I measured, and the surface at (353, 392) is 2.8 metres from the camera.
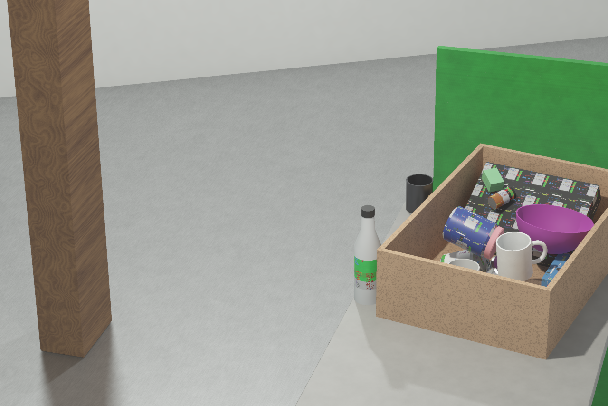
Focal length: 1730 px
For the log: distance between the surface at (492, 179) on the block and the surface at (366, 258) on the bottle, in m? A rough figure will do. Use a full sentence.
As the crow flies, the surface at (492, 179) on the block to the surface at (366, 258) on the bottle is 0.4 metres.

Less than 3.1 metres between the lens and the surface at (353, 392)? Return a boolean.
True

